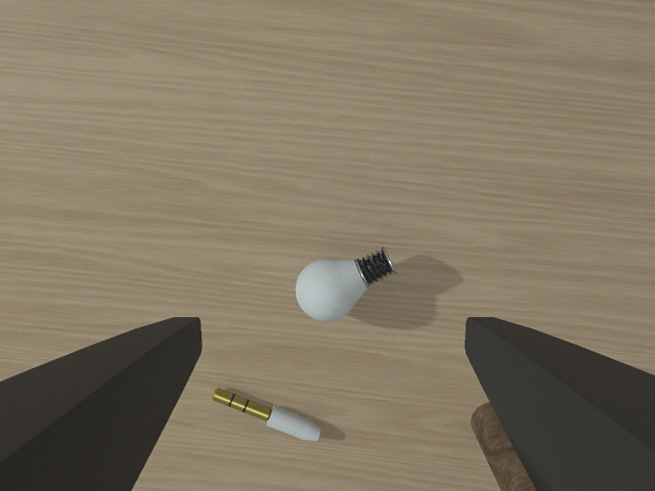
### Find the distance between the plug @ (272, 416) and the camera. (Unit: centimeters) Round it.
around 21 cm

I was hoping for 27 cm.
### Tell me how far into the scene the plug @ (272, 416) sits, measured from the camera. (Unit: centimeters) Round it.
around 21 cm

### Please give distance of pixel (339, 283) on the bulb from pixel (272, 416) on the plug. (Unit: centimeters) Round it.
around 8 cm

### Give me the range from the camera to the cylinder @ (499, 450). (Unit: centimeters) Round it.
around 18 cm

